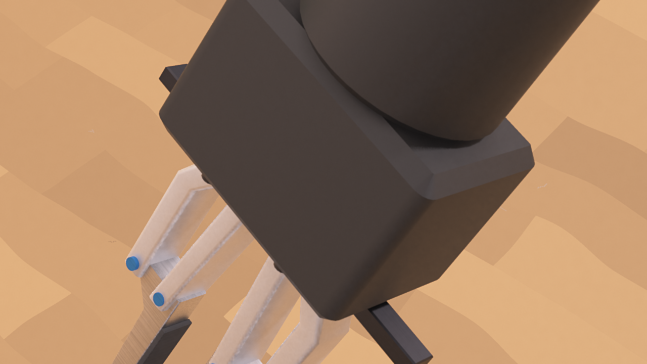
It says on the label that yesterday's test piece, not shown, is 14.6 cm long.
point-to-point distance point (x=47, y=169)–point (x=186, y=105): 51.7 cm
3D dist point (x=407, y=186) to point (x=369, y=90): 2.6 cm
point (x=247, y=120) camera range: 36.7 cm
